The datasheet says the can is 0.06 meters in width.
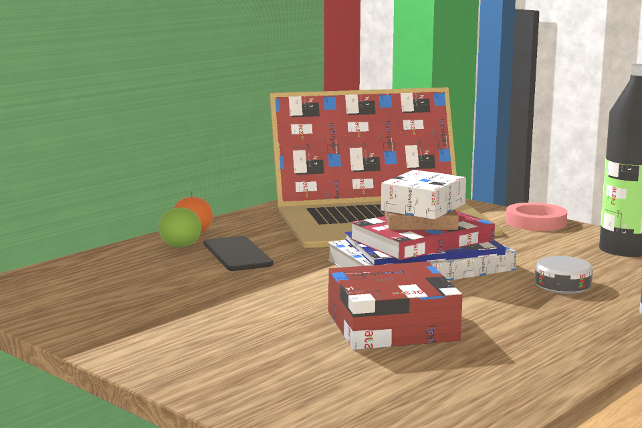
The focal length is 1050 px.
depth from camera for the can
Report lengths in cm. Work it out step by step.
Actual size = 6.0 cm (from the question)
Endpoints: (535, 273), (592, 276)
Apparent size = sqrt((592 - 535)^2 + (276 - 273)^2) = 57 px
Depth = focal length * actual size / apparent size = 1050 * 6.0 / 57 = 110.5 cm
